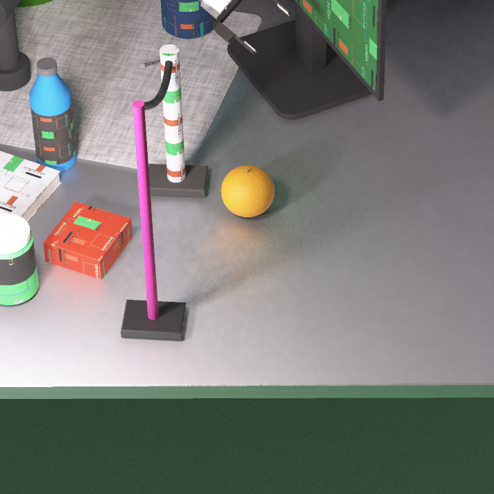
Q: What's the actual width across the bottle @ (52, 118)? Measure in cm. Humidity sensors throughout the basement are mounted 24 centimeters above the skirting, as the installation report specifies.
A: 6
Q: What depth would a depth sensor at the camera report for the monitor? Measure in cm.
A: 314
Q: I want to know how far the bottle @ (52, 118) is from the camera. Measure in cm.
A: 312
